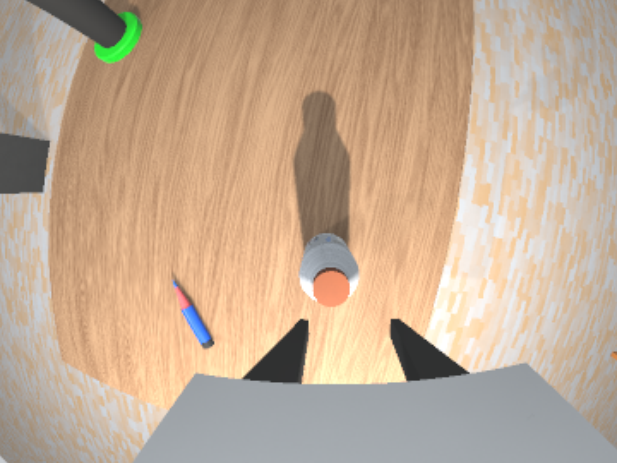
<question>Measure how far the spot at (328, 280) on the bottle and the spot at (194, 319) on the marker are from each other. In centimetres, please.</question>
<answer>23.4 cm</answer>
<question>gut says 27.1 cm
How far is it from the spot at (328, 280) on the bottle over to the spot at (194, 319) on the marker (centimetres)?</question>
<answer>About 23.4 cm.</answer>
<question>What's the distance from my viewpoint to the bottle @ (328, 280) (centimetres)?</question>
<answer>Close to 22.4 cm.</answer>
